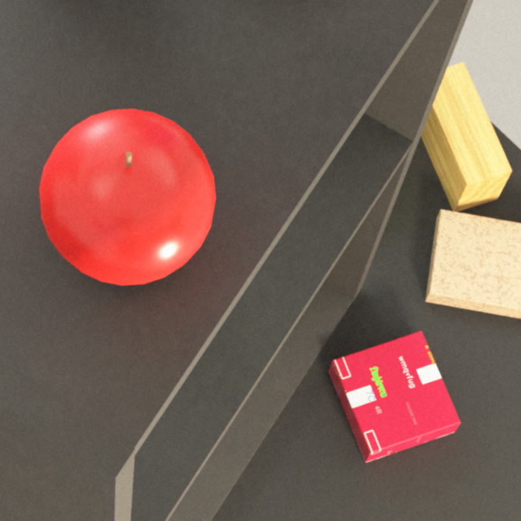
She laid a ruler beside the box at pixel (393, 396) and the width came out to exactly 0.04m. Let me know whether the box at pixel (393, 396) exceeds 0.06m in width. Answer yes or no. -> No.
